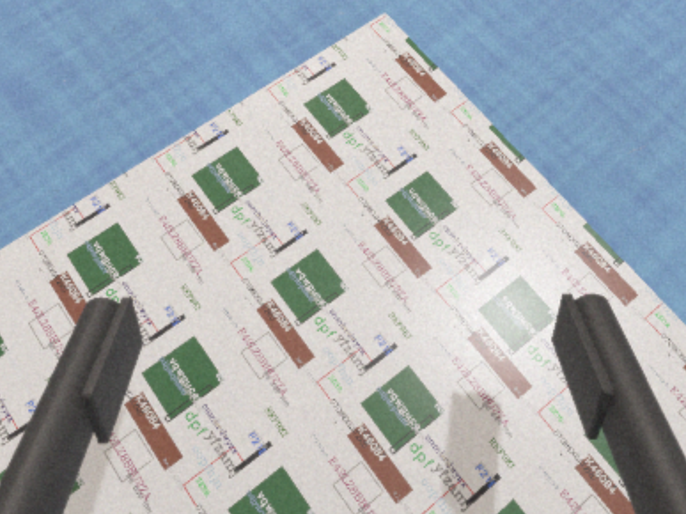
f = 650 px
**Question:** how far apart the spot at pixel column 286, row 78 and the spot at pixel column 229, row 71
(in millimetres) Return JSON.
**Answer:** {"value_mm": 23}

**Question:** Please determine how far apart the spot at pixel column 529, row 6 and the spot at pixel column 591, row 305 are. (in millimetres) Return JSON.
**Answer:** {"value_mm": 160}

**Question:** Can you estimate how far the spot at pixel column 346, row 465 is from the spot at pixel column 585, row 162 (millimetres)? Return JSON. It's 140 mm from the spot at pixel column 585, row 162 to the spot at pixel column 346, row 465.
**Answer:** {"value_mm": 140}

